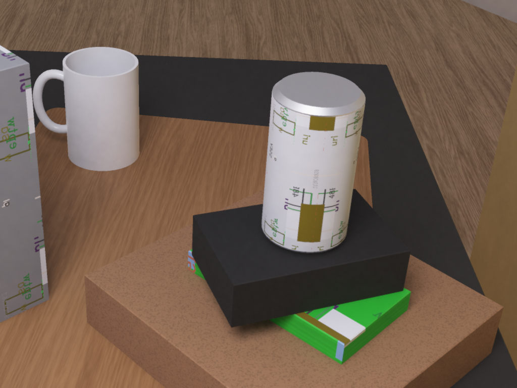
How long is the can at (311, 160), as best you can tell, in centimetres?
Approx. 13.3 cm.
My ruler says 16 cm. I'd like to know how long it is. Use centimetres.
16 cm.
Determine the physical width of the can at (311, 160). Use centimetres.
Approx. 7.7 cm.
